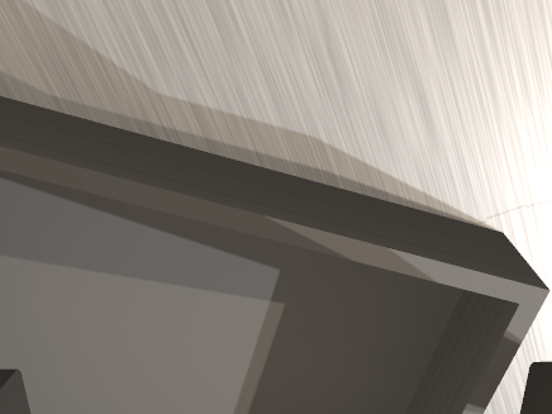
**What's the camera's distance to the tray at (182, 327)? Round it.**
14cm

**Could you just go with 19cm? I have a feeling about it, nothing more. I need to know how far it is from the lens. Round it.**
14cm

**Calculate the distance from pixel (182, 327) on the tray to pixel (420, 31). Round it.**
8cm

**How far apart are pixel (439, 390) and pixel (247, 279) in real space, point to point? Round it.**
5cm

